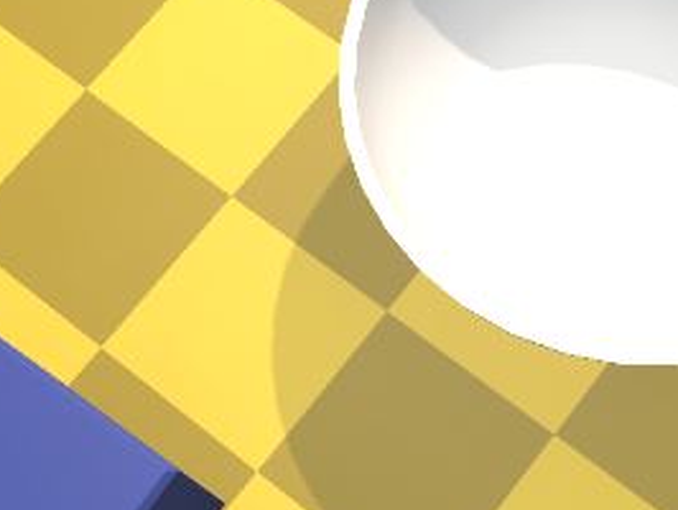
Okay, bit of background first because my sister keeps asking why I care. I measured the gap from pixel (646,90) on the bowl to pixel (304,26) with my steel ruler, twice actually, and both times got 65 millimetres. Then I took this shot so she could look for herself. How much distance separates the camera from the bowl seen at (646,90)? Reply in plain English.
The depth is 196 millimetres.
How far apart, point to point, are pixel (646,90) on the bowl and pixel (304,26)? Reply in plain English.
Based on your figure, 65 millimetres.
